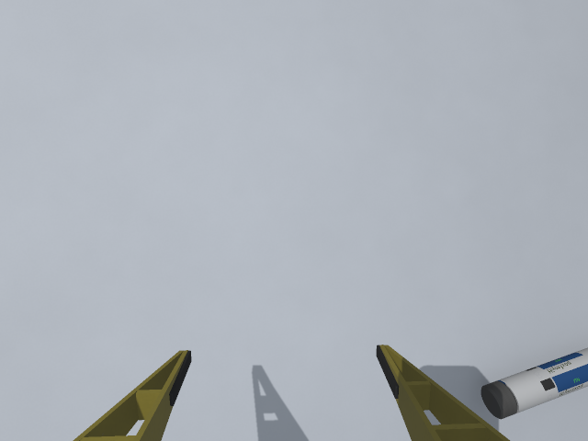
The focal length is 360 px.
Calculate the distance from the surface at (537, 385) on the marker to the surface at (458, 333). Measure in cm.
4.3 centimetres
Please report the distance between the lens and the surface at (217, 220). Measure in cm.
18.3 centimetres
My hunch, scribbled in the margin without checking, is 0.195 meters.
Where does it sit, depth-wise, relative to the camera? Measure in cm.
18.3 centimetres
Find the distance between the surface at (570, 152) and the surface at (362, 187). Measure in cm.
12.7 centimetres
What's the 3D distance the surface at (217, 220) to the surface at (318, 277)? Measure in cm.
6 centimetres
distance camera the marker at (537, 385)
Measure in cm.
18.4 centimetres
